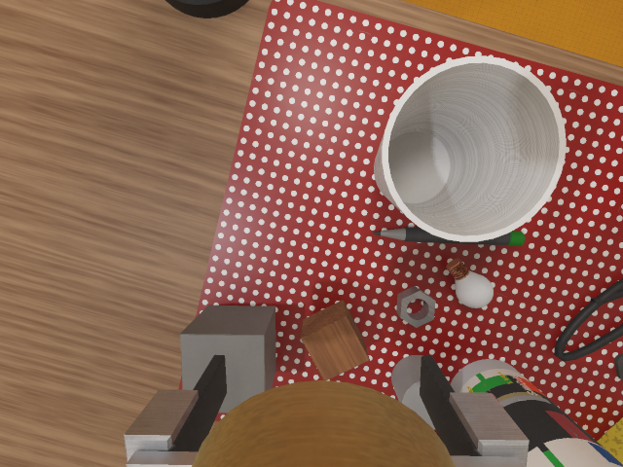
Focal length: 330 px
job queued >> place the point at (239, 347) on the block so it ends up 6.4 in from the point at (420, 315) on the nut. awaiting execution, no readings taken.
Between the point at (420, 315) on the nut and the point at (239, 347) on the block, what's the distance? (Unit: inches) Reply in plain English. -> Going straight from the point at (420, 315) on the nut to the point at (239, 347) on the block covers 5.5 in.
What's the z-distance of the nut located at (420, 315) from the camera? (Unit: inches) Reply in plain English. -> Measured from the camera, the nut located at (420, 315) is 10.1 in away.
